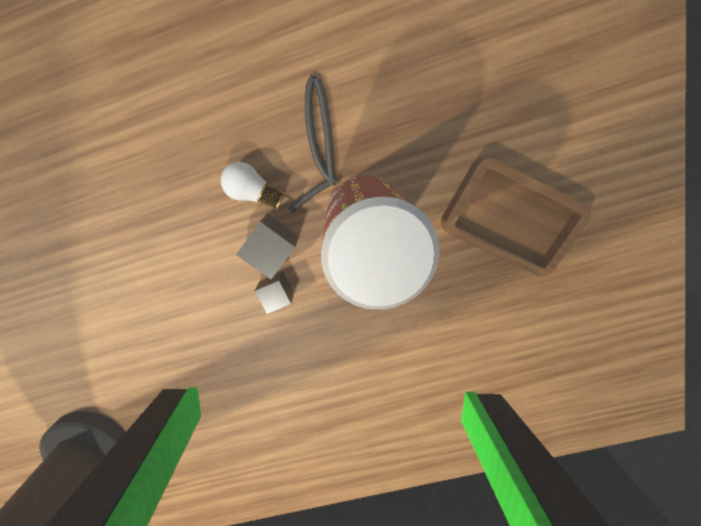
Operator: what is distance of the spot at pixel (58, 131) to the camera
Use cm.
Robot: Approximately 29.3 centimeters.
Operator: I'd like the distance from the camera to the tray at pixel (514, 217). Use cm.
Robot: Approximately 32.8 centimeters.
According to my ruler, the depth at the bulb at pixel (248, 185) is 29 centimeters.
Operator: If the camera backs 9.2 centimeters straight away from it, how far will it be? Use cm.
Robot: 38.2 centimeters.
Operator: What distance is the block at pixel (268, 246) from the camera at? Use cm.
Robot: Approximately 29.8 centimeters.
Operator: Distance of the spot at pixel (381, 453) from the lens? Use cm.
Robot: Approximately 41.2 centimeters.
